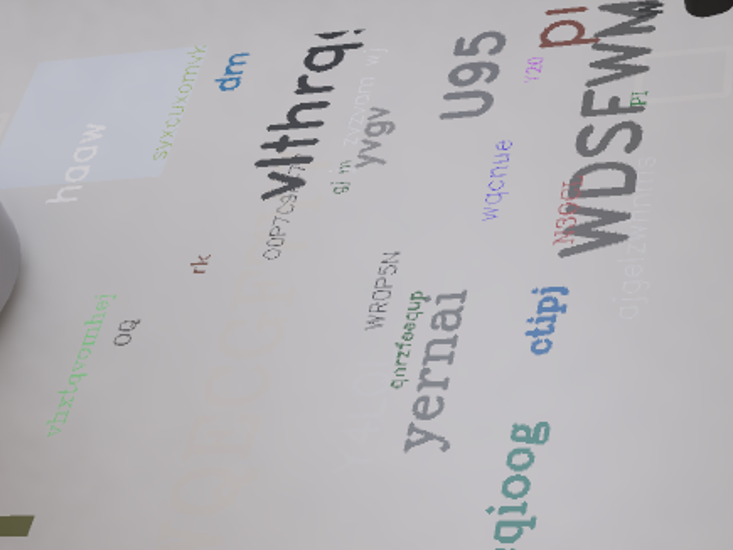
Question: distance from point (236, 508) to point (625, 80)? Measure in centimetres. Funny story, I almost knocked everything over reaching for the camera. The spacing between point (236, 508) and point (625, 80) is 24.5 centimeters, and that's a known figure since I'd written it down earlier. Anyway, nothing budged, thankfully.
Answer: 24.5

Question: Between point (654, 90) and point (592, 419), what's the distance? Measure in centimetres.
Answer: 17

